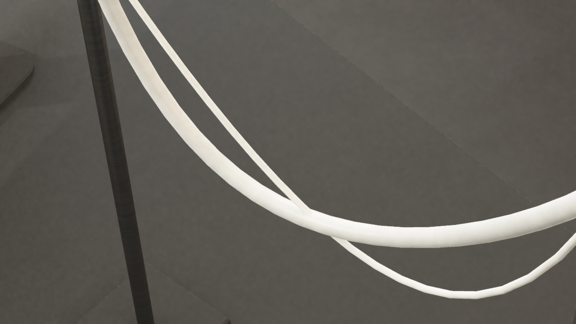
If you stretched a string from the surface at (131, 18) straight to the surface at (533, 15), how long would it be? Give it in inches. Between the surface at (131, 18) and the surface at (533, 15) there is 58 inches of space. 58 inches
